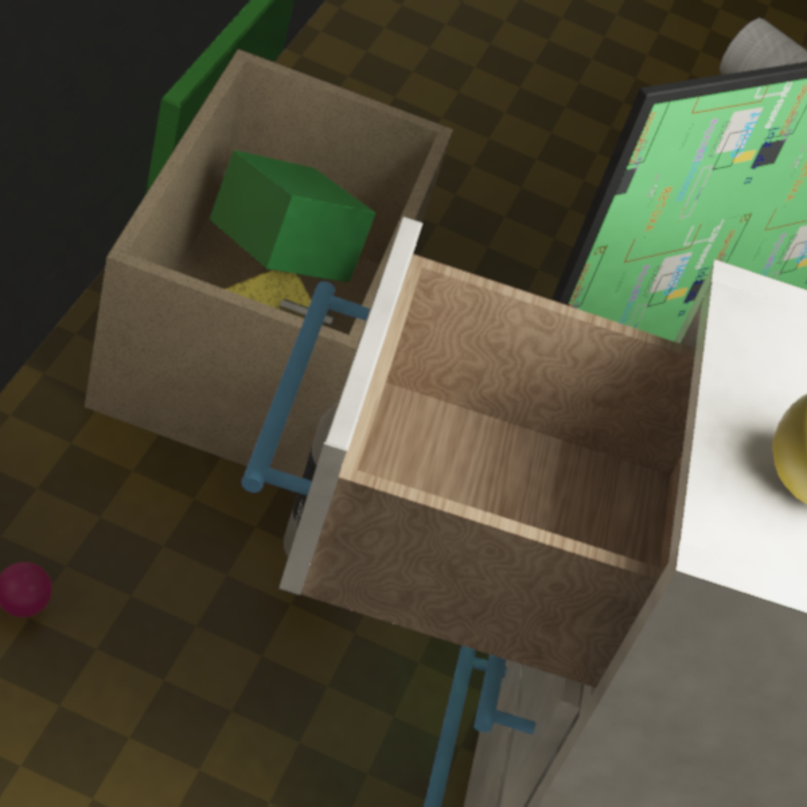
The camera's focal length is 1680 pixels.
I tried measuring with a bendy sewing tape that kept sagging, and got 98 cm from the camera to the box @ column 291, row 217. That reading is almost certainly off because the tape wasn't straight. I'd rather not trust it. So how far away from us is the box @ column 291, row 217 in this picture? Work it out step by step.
True size ≈ 13.2 cm
Opposite edges: (218, 193), (363, 243)
Apparent size = √((363 - 218)² + (243 - 193)²) = 153 px
Depth = focal length × true size / apparent size = 1680 × 13.2 / 153 = 144.9 cm
